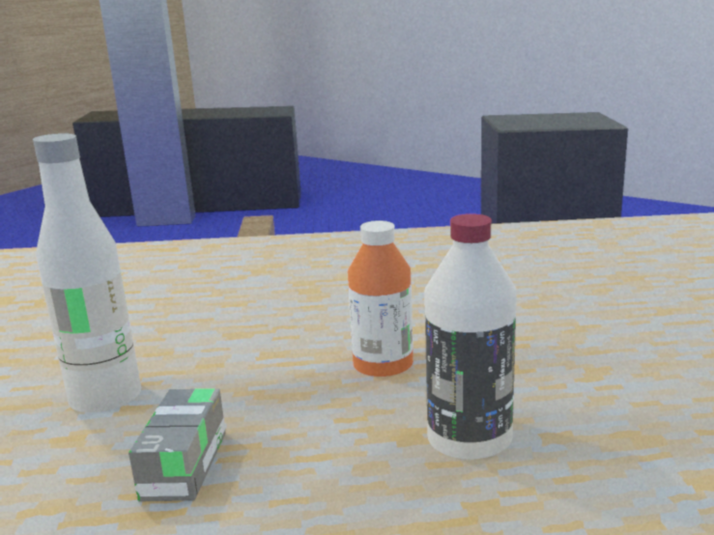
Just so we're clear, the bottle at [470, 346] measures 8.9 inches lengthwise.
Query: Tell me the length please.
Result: 8.9 inches, as you mentioned.
